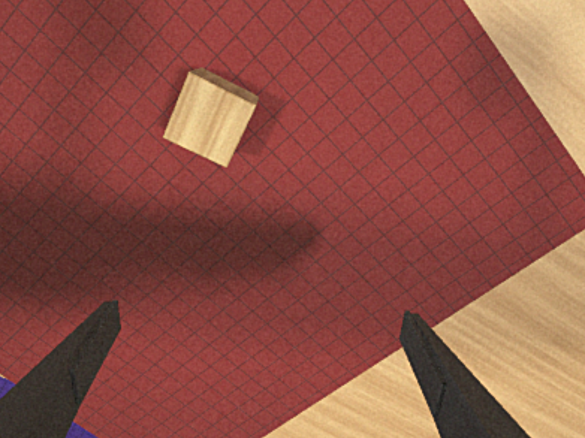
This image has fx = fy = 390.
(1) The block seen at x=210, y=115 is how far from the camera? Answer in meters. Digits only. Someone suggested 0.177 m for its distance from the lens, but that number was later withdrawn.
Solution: 0.17
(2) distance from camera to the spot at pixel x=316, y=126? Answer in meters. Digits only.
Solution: 0.205
